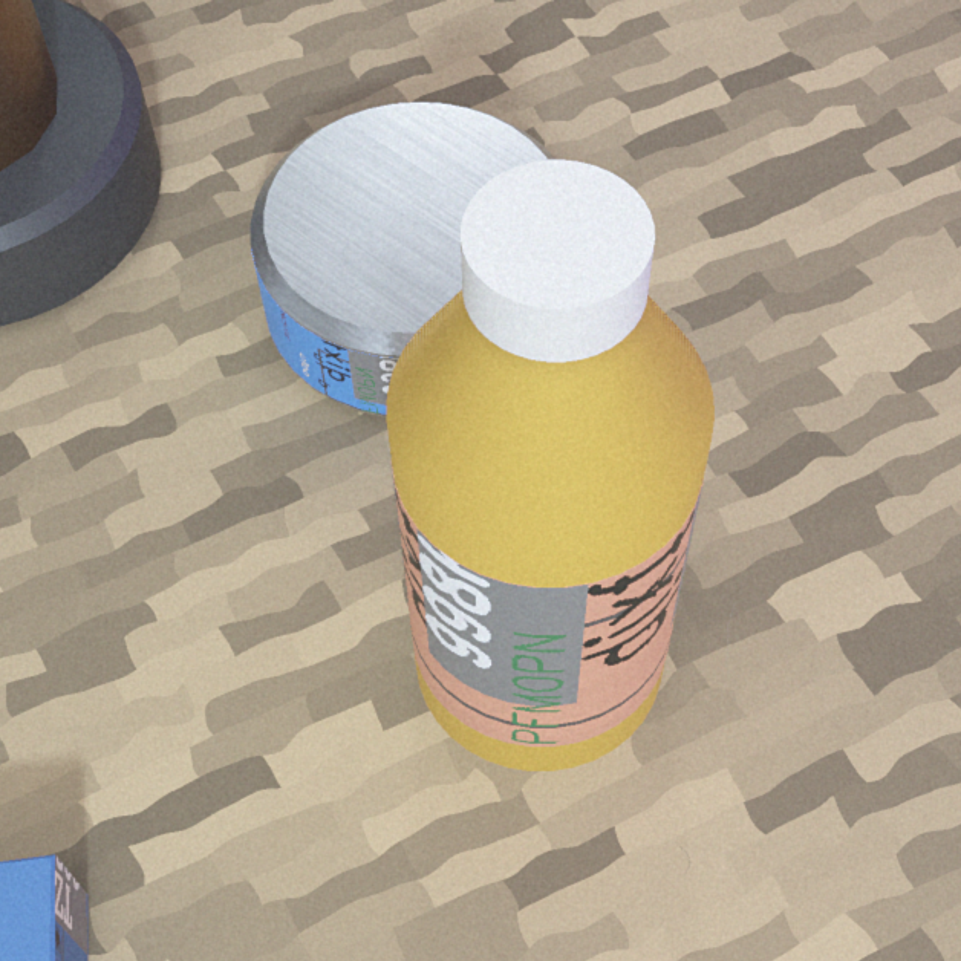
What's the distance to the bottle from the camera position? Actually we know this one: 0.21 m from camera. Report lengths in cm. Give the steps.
Distance from the camera: about 21.0 cm (from the question)
So the depth is 21.0 cm.
